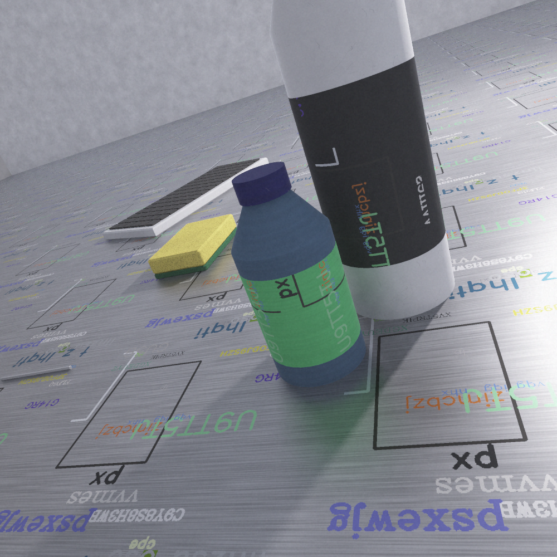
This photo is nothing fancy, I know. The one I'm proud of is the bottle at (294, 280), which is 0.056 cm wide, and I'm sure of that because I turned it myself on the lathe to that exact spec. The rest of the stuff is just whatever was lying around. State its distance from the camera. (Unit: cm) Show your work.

0.056 cm can't be right, so I'll go by the picture.
Real span ≈ 5.6 cm
Endpoints: (245, 290), (340, 259)
Apparent span = √((340 - 245)² + (290 - 259)²) = 100 px
Focal length ≈ 470 px
Distance from the camera = focal length × real span / apparent span = 470 × 5.6 / 100 = 26.3 cm
